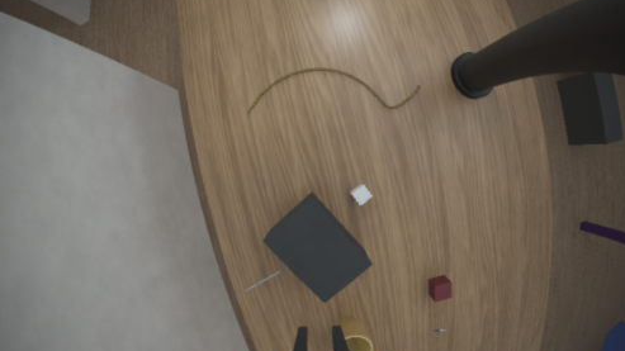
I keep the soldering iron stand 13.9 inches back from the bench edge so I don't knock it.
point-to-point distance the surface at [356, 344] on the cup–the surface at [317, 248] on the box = 8.9 inches
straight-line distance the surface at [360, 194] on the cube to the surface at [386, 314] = 9.8 inches
